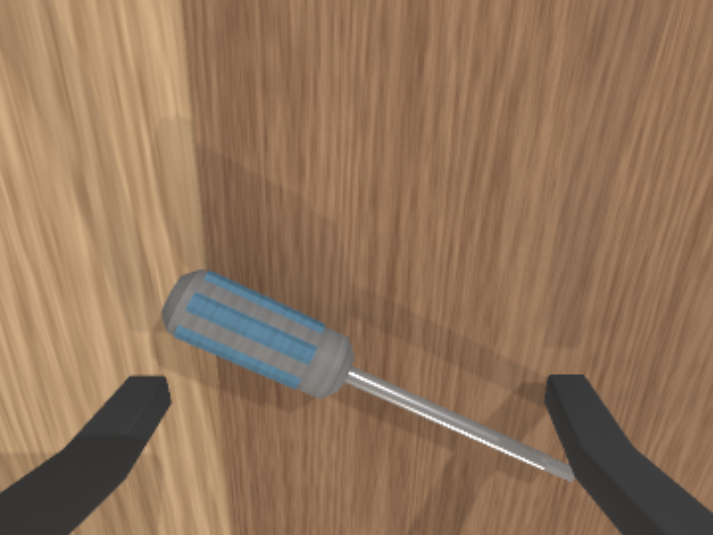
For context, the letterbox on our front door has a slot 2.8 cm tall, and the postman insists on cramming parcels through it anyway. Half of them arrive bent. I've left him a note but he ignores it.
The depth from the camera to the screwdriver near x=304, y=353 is 12.1 cm.
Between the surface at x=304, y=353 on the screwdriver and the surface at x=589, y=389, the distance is 7 cm.
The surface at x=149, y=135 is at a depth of 12.1 cm.
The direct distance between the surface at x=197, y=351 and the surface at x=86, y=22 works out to 8 cm.
